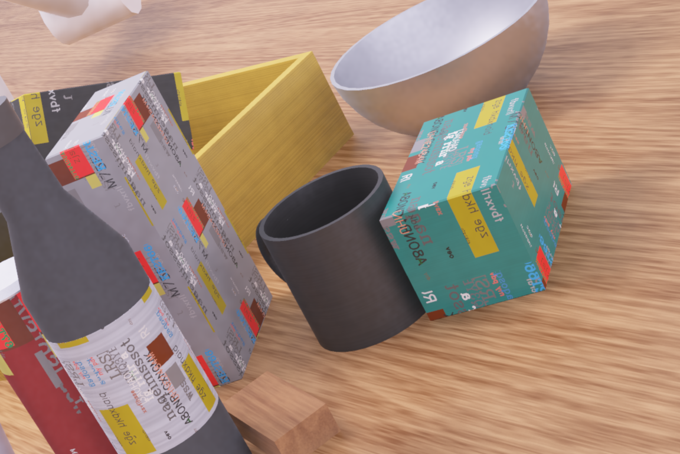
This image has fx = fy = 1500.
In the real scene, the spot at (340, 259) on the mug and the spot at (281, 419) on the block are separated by 99 mm, point to point.
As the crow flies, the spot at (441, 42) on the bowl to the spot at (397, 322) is 369 mm.
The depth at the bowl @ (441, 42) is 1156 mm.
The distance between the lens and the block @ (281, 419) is 783 mm.
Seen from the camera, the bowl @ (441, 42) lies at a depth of 1156 mm.
